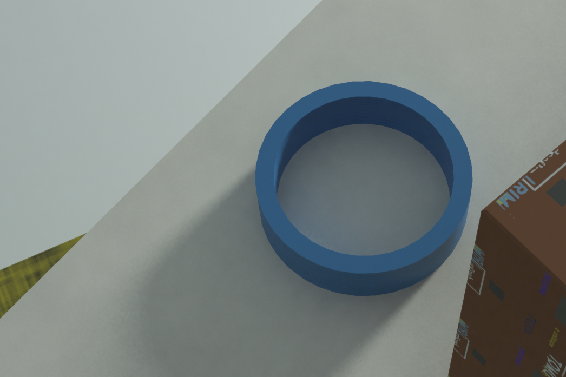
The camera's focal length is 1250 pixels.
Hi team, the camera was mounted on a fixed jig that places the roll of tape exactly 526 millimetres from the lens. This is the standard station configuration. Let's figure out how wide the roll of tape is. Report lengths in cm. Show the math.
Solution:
Distance from the camera = 52.6 cm (given)
Edges: (256, 188), (471, 188)
Size in the image = 471 - 256 = 215 px
True size = distance from the camera * size in the image / focal length = 52.6 * 215 / 1250 = 9.0 cm
